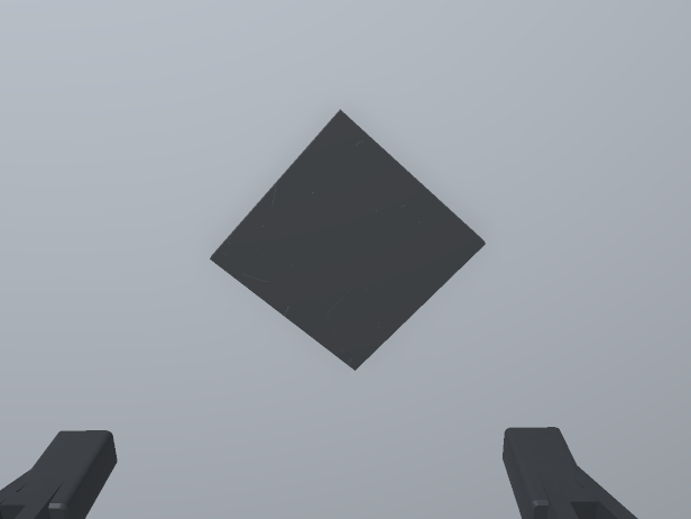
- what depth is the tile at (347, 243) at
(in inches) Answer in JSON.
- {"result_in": 9.9}
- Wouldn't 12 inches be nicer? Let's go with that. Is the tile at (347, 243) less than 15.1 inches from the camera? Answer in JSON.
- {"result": true}
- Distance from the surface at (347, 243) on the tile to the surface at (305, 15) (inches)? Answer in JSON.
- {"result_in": 3.4}
